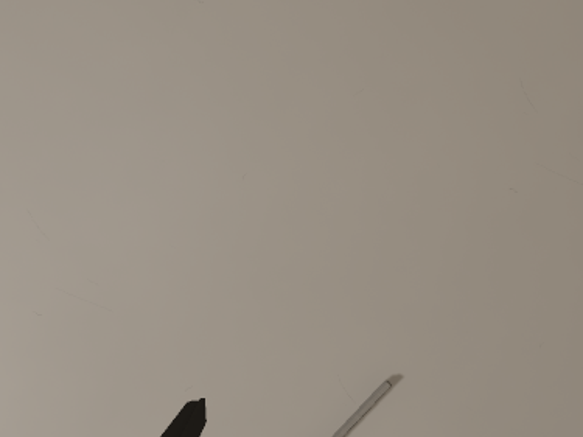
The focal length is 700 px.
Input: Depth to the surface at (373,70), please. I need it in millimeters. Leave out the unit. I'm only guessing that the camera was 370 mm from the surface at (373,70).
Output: 302
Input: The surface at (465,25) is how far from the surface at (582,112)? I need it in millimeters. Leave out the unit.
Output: 65
